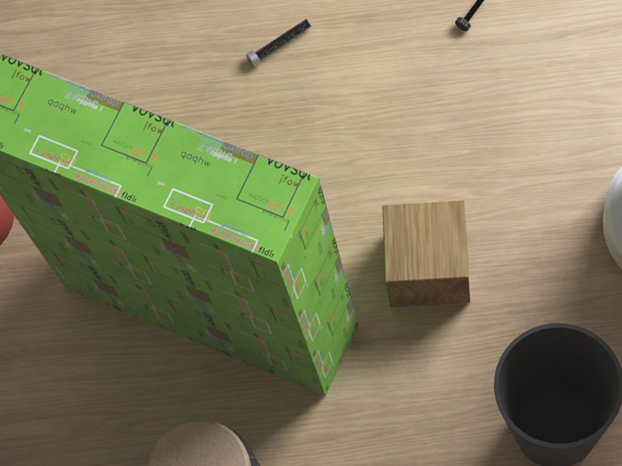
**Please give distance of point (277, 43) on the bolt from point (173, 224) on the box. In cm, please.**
36.8cm

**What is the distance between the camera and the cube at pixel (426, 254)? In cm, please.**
133.2cm

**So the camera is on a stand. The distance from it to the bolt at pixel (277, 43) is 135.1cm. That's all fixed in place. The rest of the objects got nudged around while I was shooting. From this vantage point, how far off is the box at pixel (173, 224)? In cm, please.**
103.5cm

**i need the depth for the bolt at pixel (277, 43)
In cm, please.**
135.1cm

